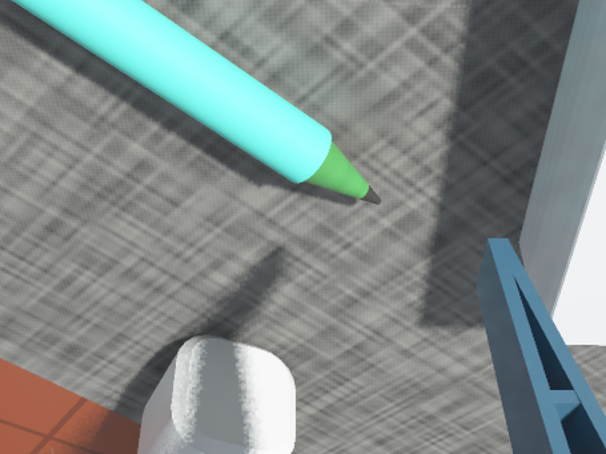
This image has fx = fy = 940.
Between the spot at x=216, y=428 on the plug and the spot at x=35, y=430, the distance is 2.9 inches.
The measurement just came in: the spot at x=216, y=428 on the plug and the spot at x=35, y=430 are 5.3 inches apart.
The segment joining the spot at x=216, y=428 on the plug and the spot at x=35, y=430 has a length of 5.3 inches.
